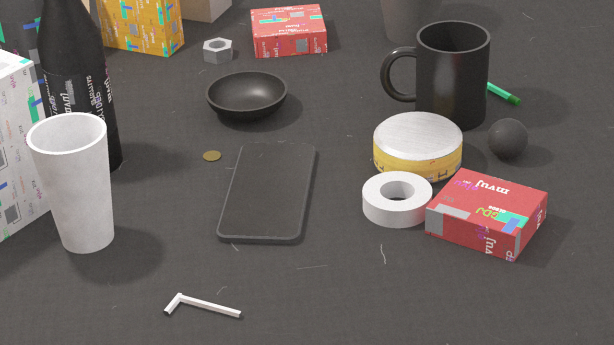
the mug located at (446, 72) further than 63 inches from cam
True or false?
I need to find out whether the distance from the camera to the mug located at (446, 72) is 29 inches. False
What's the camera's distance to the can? ~38 inches
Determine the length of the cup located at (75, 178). ~5 inches
